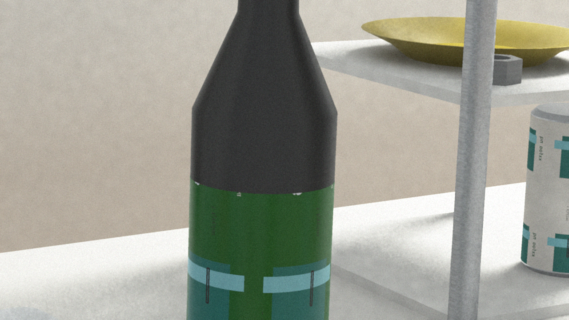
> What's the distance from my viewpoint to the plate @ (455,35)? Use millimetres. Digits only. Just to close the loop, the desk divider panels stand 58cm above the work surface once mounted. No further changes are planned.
1295
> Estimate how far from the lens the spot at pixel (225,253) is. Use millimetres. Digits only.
832
